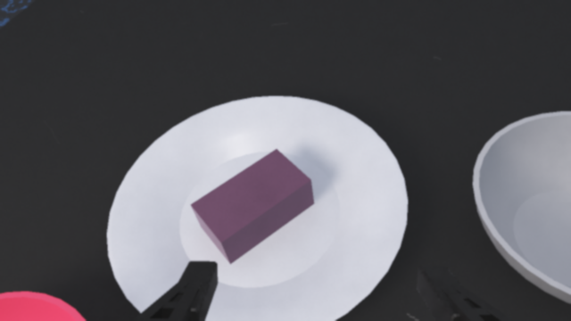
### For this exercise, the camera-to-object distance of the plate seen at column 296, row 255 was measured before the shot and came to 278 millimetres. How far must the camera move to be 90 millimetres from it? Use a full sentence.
That comes to 188 millimetres.

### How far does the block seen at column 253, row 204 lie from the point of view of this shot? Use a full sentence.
In camera coordinates, the block seen at column 253, row 204 has a depth of 275 millimetres.

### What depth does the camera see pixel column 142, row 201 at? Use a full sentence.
The range from the camera to pixel column 142, row 201 is 305 millimetres.

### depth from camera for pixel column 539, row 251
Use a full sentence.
The distance between the lens and pixel column 539, row 251 is 261 millimetres.

